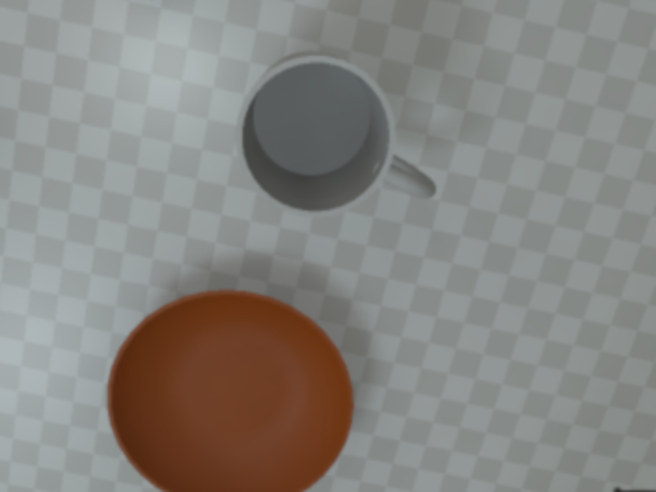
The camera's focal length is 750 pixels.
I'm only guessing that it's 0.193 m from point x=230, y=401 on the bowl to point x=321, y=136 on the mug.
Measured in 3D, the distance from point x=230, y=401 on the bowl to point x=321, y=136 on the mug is 0.19 m.
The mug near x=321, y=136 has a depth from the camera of 0.462 m.
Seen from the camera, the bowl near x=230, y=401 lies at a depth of 0.508 m.
